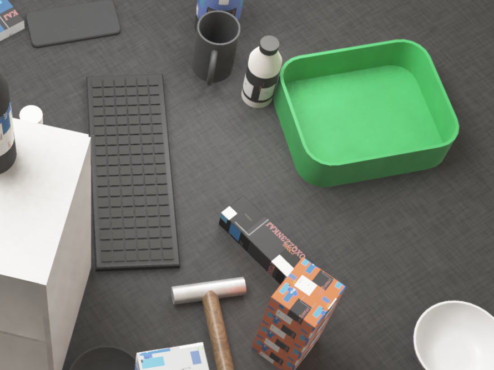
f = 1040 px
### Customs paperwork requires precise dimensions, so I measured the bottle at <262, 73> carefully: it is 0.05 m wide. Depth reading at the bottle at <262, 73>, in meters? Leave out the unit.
1.62

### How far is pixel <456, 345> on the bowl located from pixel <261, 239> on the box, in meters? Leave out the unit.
0.32

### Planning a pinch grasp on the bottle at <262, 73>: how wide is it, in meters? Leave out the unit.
0.05

